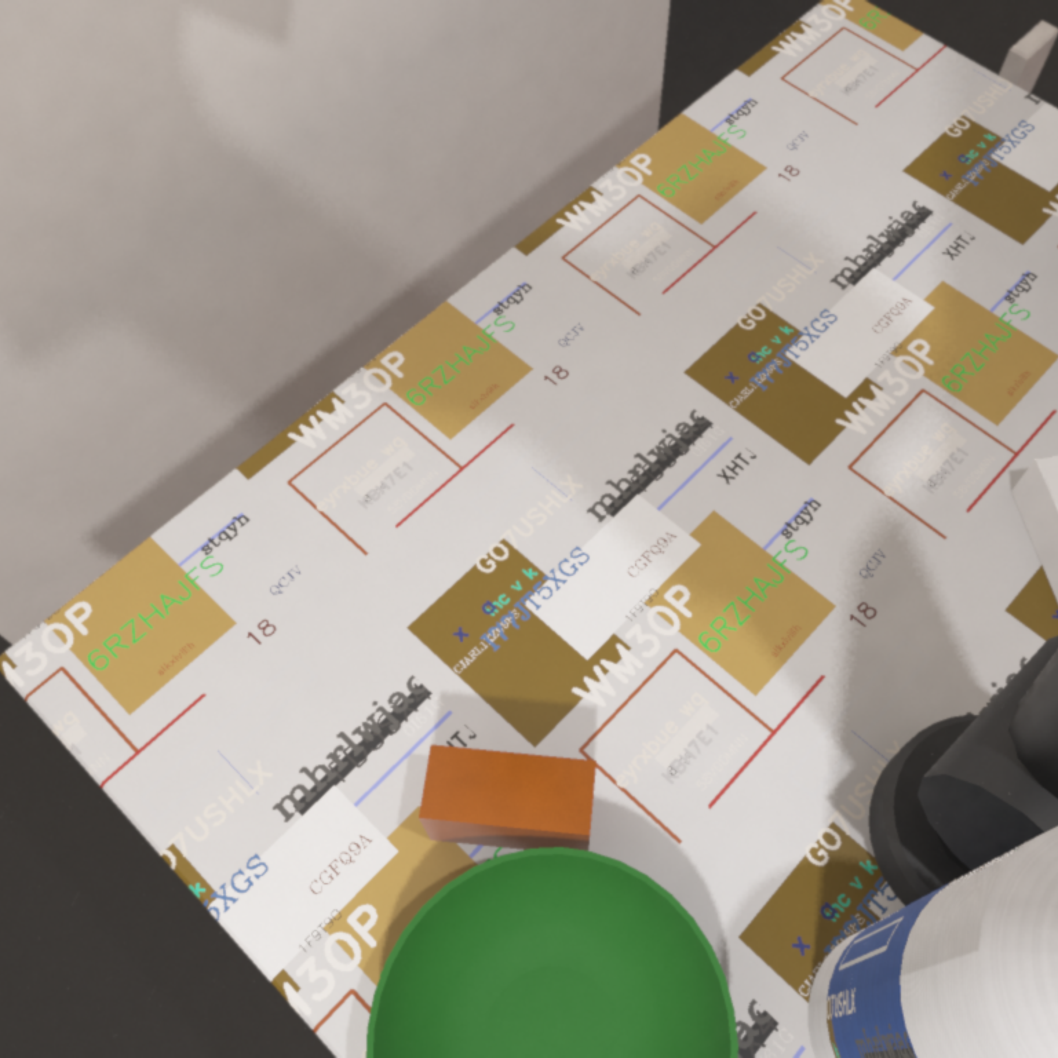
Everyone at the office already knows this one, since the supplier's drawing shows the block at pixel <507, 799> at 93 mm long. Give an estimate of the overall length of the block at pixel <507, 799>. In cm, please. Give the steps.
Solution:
Actual size ≈ 9.3 cm (as stated)
There's nothing to calculate: the length is 9.3 cm.
